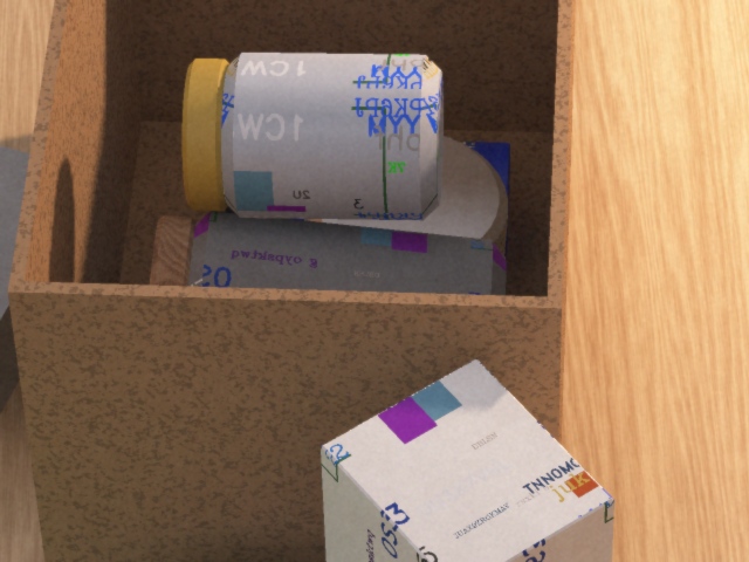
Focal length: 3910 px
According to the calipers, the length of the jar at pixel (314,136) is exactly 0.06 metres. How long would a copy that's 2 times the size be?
0.12 metres
